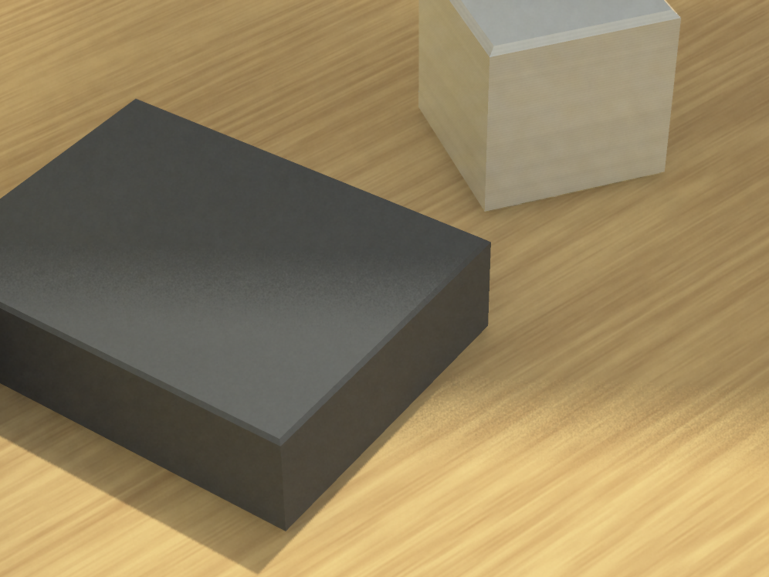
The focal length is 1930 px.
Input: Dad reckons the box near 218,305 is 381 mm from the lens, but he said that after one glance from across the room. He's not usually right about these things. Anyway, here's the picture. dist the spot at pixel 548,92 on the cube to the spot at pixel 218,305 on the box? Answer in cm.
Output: 9.1
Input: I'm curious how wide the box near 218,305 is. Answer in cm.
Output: 9.5
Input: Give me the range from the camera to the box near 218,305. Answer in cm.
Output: 37.1
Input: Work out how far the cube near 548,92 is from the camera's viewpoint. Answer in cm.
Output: 40.9
